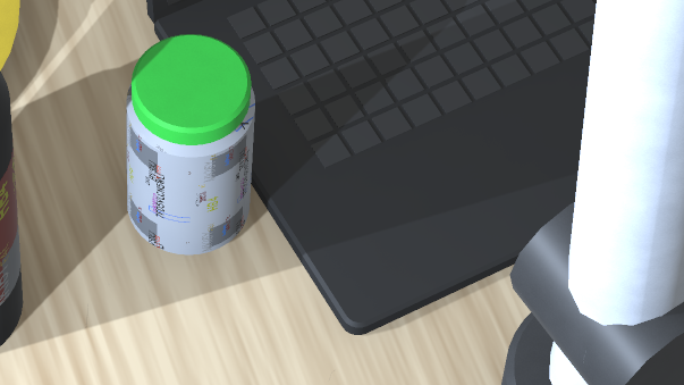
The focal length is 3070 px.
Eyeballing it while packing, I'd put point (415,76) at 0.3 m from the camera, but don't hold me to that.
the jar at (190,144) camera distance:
1.54 m
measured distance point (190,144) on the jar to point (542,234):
0.19 m
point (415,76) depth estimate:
1.68 m
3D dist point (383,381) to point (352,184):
0.11 m
